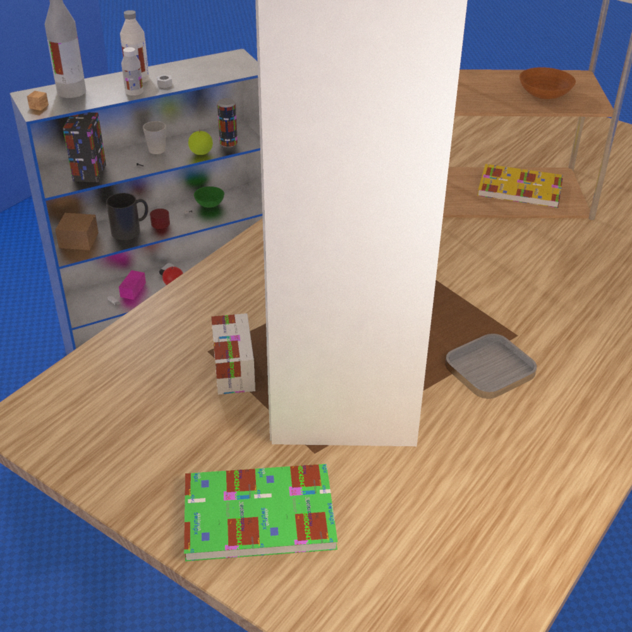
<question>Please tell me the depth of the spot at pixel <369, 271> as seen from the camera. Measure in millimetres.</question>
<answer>About 1249 millimeters</answer>
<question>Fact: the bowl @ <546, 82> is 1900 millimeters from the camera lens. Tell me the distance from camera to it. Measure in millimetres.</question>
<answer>1900 millimeters</answer>
